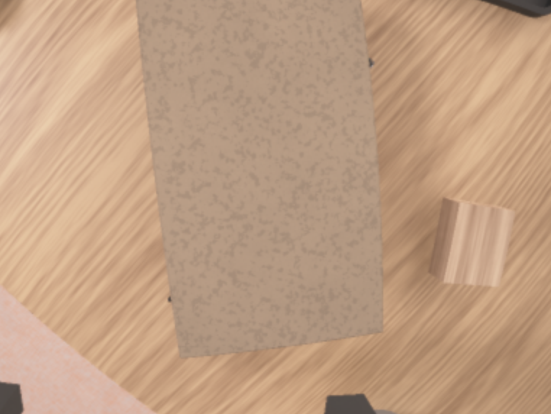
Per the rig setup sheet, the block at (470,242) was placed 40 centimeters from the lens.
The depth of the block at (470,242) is 40 centimeters.
